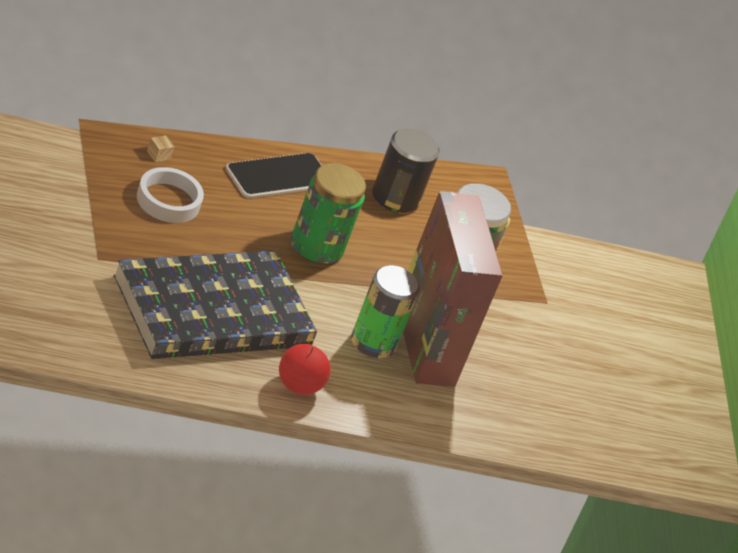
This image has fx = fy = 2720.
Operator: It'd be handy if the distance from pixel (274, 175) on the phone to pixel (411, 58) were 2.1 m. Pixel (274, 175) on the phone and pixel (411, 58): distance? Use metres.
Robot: 1.77 m
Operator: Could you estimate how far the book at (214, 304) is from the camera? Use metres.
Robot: 3.71 m
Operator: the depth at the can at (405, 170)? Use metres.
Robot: 3.96 m
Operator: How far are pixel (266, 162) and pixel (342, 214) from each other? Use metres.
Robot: 0.23 m
